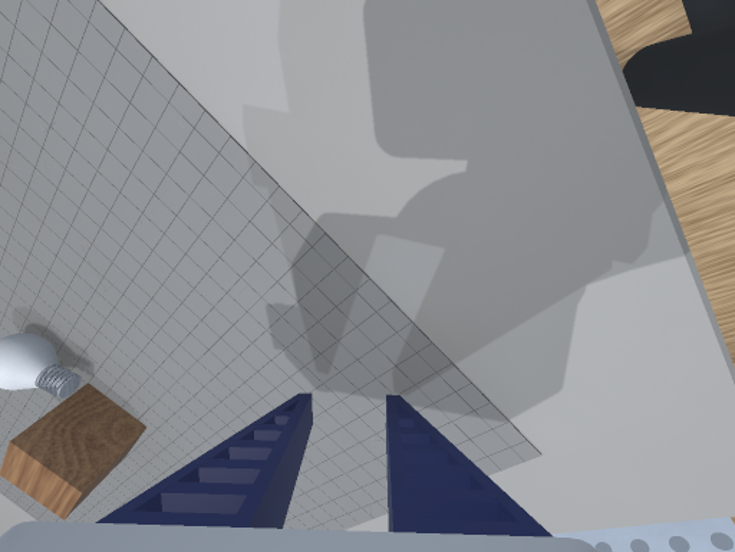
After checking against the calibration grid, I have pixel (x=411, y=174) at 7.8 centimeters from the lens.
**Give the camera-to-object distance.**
7.8 centimeters

